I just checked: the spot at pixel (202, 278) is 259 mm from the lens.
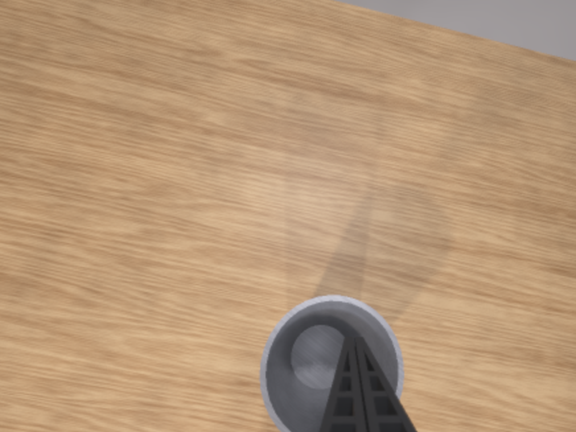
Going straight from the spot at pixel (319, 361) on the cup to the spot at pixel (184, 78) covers 274 mm.
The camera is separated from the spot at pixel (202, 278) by 259 mm.
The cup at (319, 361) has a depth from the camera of 231 mm.
